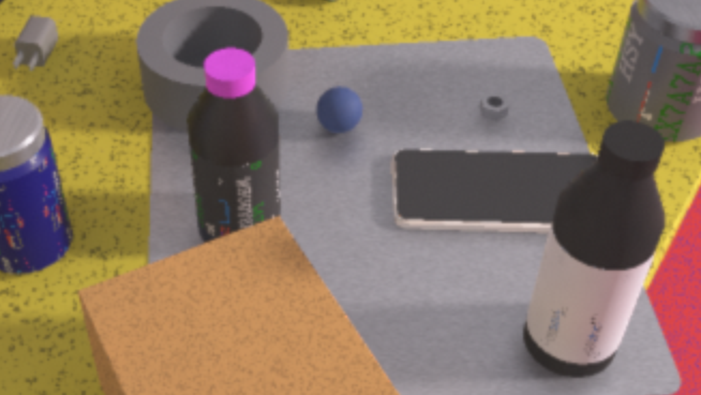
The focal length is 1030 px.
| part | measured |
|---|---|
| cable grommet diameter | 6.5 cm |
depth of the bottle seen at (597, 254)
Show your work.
True size ~ 5.4 cm
Opposite edges: (549, 231), (649, 265)
Apparent size = sqrt((649 - 549)**2 + (265 - 231)**2) = 106 px
Distance = focal length * true size / apparent size = 1030 * 5.4 / 106 = 52.5 cm
